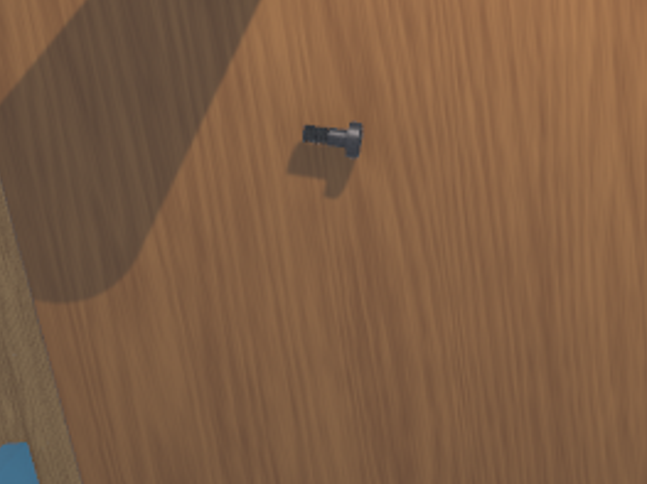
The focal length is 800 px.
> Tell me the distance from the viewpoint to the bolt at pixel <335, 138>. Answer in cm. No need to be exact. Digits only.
41
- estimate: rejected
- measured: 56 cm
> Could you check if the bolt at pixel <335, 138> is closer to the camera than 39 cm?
No.
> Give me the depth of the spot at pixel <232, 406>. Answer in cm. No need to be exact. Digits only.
66
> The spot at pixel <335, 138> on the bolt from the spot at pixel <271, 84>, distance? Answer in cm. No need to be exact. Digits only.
6
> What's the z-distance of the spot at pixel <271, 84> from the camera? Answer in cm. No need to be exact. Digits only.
57
